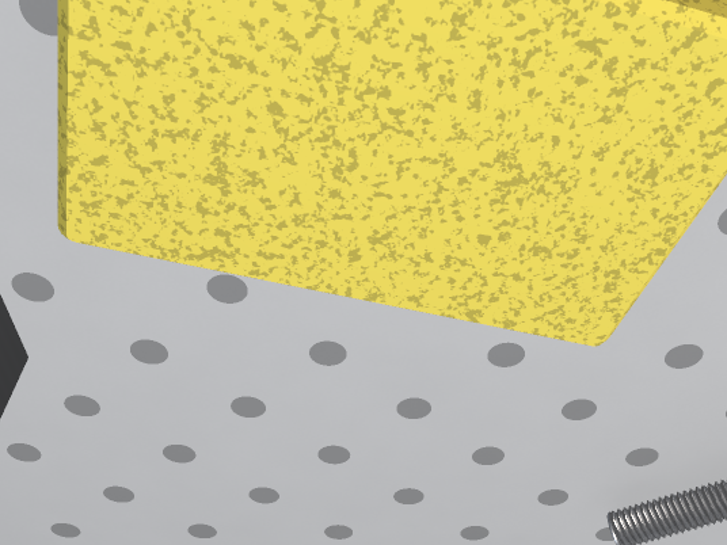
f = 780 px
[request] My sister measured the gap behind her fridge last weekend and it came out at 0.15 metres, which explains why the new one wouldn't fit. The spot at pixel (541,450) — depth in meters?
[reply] About 0.231 metres.
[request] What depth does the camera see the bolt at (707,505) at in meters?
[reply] About 0.229 metres.
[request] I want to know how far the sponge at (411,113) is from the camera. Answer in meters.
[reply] About 0.114 metres.
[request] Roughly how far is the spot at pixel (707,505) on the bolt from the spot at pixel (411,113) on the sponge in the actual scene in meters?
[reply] About 0.176 metres.
